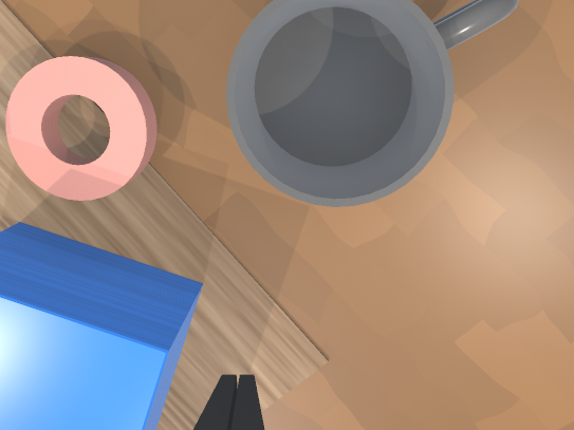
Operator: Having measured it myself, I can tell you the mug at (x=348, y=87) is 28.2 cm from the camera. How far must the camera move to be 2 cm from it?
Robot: 26.2 cm
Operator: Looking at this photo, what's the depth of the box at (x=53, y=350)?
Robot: 23.7 cm
